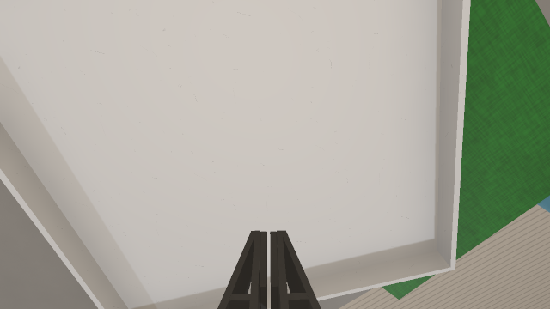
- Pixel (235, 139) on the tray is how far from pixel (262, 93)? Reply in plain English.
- Pixel (235, 139) on the tray and pixel (262, 93) are 4 centimetres apart.
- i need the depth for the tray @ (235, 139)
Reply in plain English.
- The distance from the camera to the tray @ (235, 139) is 21.7 centimetres.
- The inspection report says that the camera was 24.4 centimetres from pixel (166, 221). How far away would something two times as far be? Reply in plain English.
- That comes to 48.8 centimetres.
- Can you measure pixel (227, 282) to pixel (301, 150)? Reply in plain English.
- Between pixel (227, 282) and pixel (301, 150), the distance is 15 centimetres.
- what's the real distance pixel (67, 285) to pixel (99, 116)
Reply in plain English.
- As the crow flies, pixel (67, 285) to pixel (99, 116) is 17.4 centimetres.
